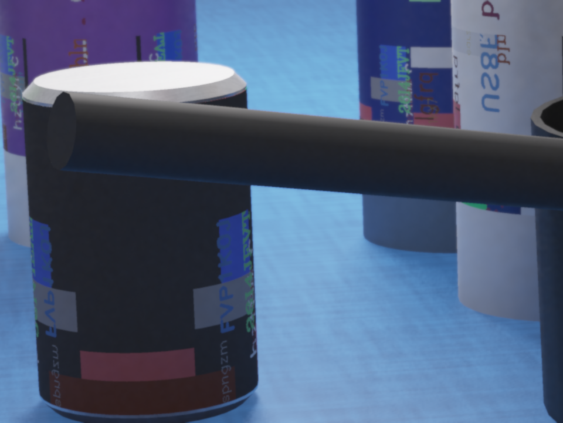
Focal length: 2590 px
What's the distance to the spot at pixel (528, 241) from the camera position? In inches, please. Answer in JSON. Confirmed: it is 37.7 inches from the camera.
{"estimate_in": 37.7}
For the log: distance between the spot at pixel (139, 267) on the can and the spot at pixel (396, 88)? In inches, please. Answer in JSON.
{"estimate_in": 10.9}
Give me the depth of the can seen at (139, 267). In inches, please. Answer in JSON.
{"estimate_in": 32.6}
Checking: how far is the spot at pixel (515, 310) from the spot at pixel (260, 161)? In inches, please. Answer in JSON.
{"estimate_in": 10}
